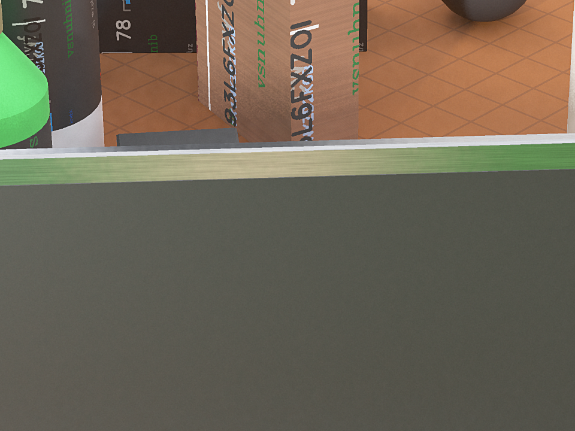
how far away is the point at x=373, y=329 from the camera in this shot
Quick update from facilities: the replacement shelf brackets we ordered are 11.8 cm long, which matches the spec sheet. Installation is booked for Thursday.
around 73.2 cm
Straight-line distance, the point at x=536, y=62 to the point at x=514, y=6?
around 4 cm
